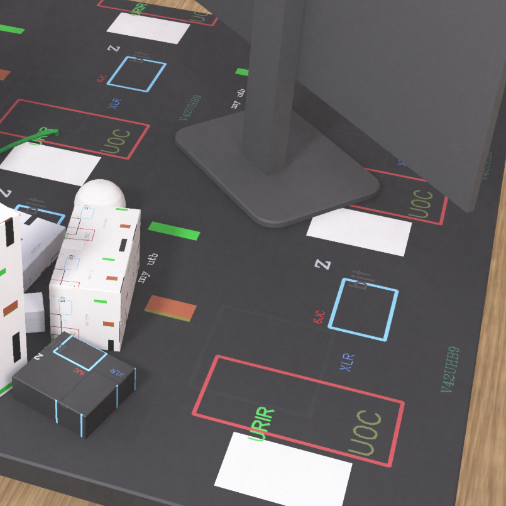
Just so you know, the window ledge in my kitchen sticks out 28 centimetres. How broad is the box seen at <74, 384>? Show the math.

Depth ≈ 102.7 cm
Endpoints: (32, 359), (117, 407)
Size in the image = √((117 − 32)² + (407 − 359)²) = 98 px
Focal length ≈ 1120 px
Actual size = depth × size in the image / focal length = 102.7 × 98 / 1120 = 9.0 cm
